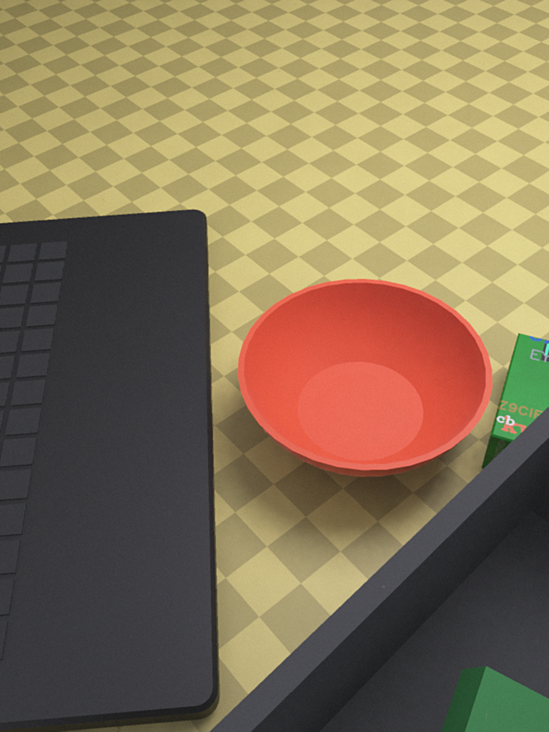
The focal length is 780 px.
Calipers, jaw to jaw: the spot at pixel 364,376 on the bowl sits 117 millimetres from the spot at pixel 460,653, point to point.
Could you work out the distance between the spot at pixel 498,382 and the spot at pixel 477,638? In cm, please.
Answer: It comes to 11.1 cm.
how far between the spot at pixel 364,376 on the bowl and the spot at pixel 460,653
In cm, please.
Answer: 11.7 cm
